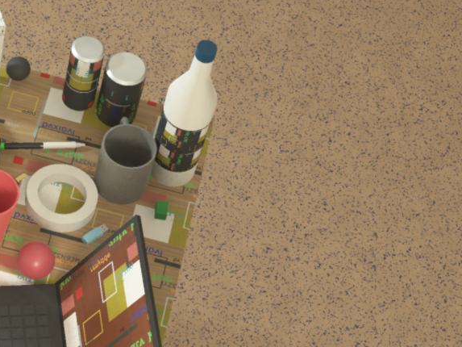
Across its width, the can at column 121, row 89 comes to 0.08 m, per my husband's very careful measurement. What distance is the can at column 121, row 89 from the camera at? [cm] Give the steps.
True size ≈ 8.0 cm, as given
Edge pixels: (100, 85), (141, 94)
Apparent size = sqrt((141 - 100)^2 + (94 - 85)^2) = 42 px
Focal length ≈ 1590 px
Distance from the camera = focal length * true size / apparent size = 1590 * 8.0 / 42 = 302.9 cm
